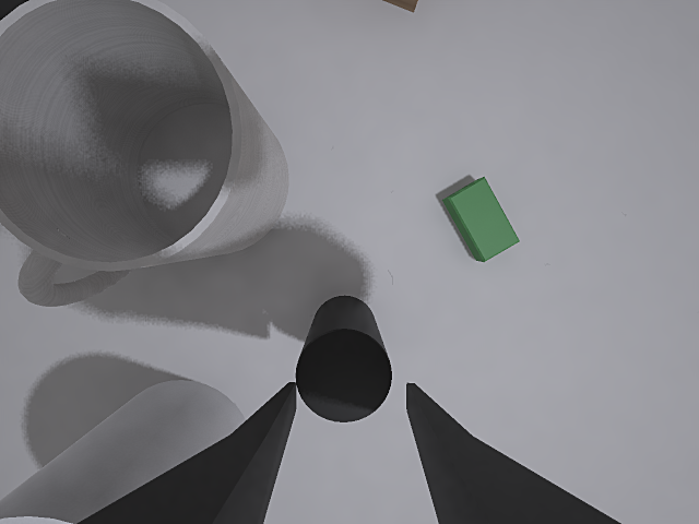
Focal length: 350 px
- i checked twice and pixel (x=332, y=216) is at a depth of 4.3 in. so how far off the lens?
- 4.3 in.
